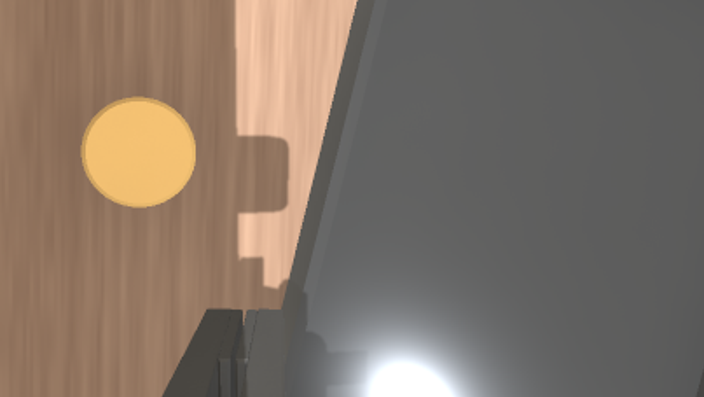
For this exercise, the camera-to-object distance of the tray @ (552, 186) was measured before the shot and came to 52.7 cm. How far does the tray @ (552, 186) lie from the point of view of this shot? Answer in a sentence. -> That's 52.7 cm.
